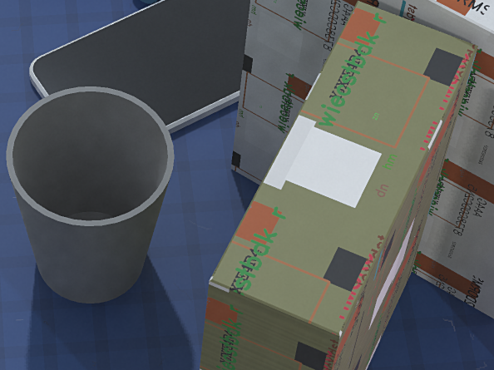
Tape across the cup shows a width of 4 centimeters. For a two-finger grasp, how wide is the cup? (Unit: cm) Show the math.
True span ≈ 4.0 cm, as given
Answer: 4.0 cm
